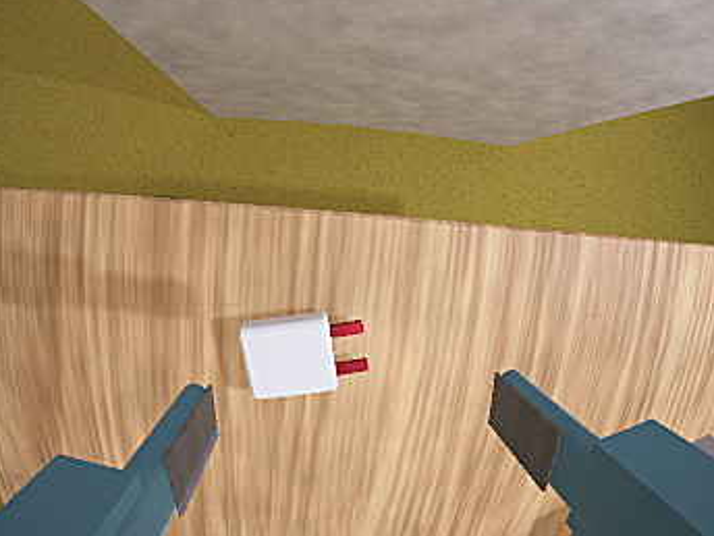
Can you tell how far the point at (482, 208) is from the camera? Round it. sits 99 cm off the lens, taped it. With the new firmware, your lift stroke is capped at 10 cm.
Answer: 99 cm from the camera.
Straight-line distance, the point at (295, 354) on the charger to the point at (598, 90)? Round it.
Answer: I get 54 cm.
